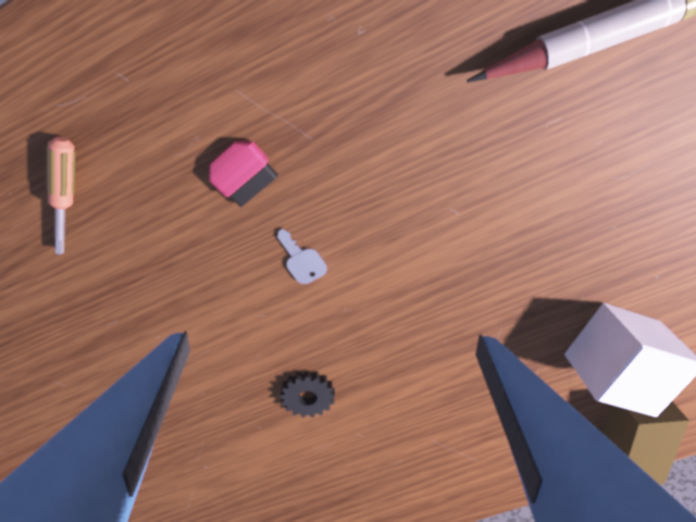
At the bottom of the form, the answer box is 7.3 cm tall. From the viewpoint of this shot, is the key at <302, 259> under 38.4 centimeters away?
Yes
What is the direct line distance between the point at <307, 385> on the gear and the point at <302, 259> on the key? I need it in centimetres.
10.2
